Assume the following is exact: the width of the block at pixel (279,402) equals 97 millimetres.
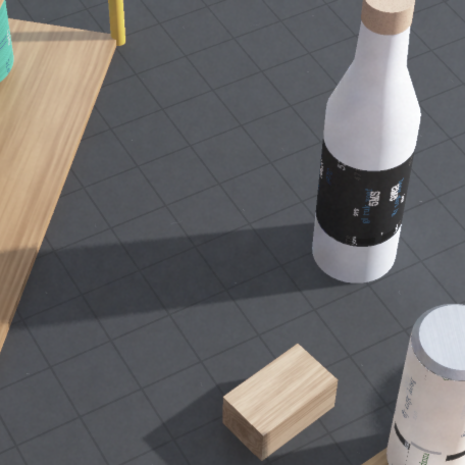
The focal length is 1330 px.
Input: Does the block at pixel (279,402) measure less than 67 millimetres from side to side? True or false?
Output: false
